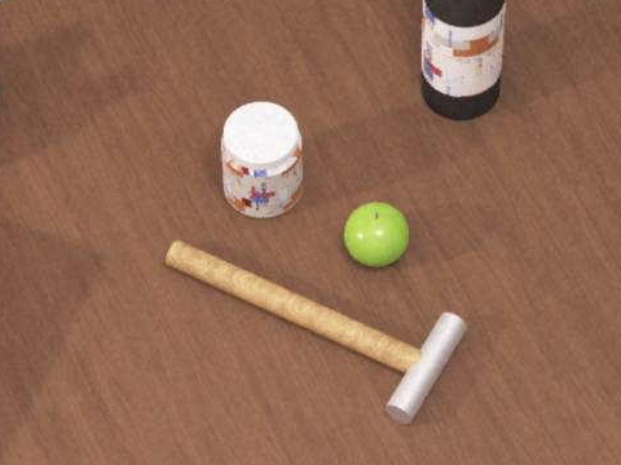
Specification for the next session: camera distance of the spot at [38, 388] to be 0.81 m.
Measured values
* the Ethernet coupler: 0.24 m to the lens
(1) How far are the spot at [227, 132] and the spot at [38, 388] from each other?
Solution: The vector from the spot at [227, 132] to the spot at [38, 388] has a length of 0.29 m.
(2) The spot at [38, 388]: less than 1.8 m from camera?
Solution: no
